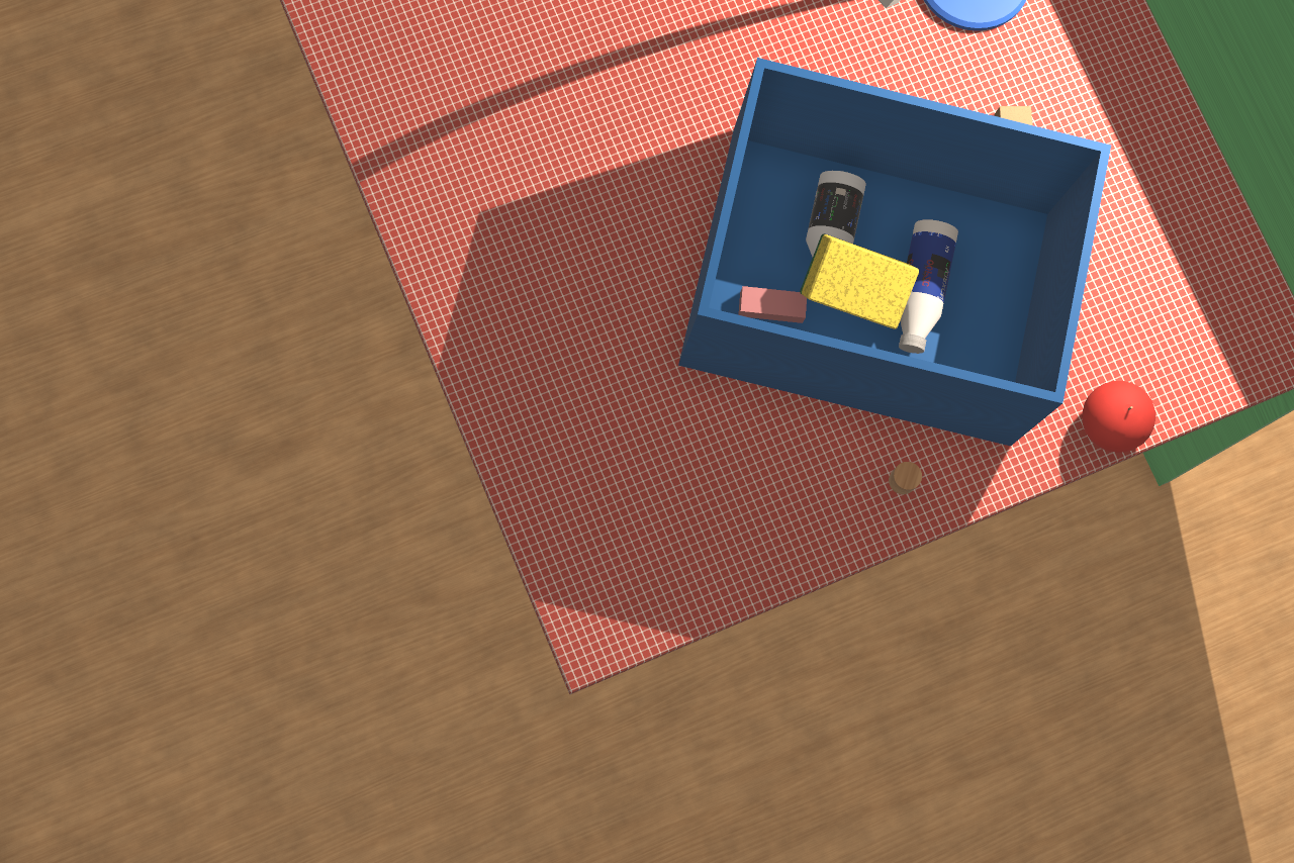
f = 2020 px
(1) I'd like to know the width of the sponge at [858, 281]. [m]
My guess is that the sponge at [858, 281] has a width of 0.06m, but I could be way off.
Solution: approximately 0.07m
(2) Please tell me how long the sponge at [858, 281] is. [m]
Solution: approximately 0.12m
